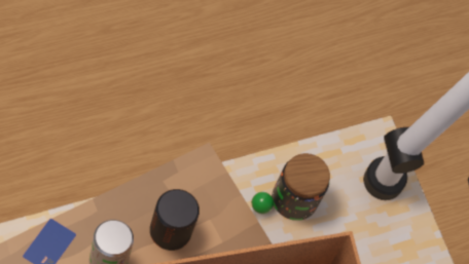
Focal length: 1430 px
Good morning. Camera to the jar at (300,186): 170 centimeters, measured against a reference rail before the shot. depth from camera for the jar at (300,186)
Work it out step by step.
Depth ≈ 170.0 cm (as stated)
There's nothing to calculate: the depth is 170.0 cm.
